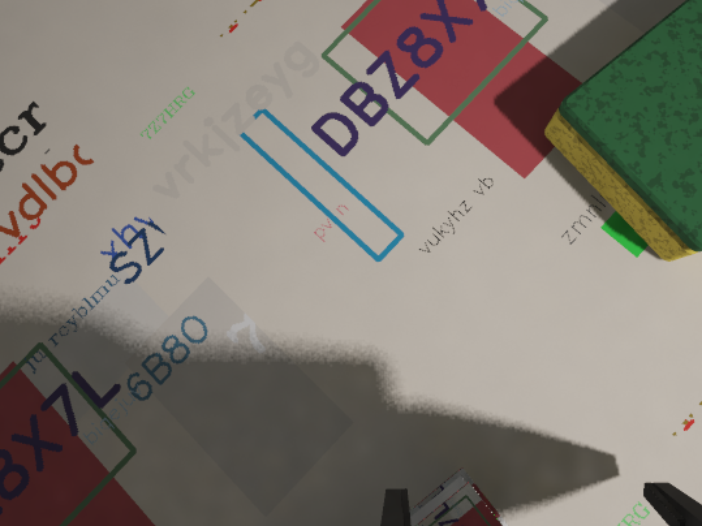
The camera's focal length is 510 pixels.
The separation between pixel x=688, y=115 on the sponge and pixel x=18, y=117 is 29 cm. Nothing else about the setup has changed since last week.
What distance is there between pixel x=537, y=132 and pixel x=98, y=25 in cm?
21.5 cm
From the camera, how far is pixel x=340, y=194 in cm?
22.3 cm
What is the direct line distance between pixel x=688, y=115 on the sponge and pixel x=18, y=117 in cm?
29 cm
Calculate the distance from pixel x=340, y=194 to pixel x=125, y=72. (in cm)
12.1 cm
